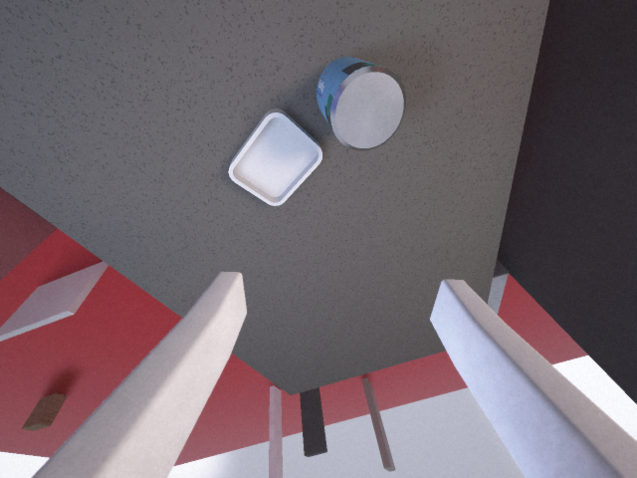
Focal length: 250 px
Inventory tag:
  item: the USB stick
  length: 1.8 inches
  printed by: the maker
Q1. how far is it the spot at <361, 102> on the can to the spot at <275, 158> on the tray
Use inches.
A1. 6.5

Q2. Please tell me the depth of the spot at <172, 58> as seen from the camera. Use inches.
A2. 10.8

